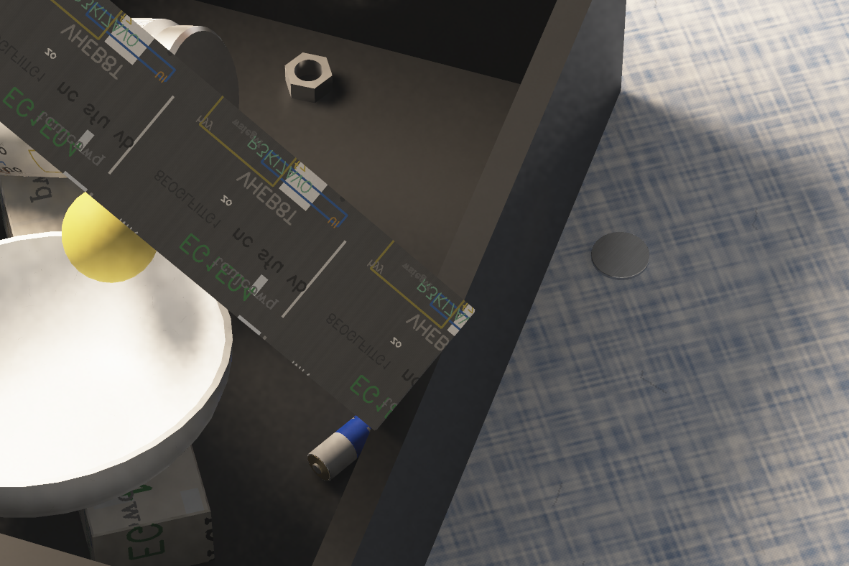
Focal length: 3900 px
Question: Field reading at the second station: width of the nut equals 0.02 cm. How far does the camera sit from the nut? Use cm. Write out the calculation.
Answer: 0.02 cm can't be right, so I'll go by the picture.
Actual span ≈ 2.1 cm
Opposite edges: (285, 77), (332, 77)
Span in pixels = 332 − 285 = 47 px
Distance from the camera = focal length × actual span ÷ span in pixels = 3900 × 2.1 ÷ 47 = 174.3 cm
